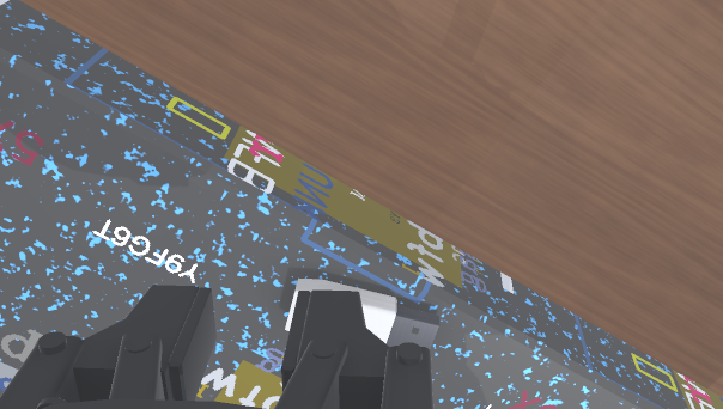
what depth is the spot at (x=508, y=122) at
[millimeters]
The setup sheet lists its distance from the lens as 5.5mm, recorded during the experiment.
Roughly 896mm. The 5.5mm figure must have the wrong number or unit.
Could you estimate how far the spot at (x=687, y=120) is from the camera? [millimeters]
~878mm
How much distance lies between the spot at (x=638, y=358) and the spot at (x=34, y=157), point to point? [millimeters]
~179mm
